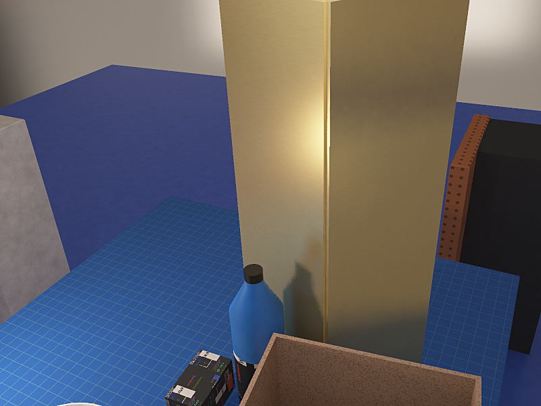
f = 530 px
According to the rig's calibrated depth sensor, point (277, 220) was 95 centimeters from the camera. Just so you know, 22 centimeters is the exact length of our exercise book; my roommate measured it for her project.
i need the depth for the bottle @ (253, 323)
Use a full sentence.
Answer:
The bottle @ (253, 323) has a depth from the camera of 93.5 centimeters.
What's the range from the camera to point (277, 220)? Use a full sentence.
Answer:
Point (277, 220) is at a depth of 95 centimeters.
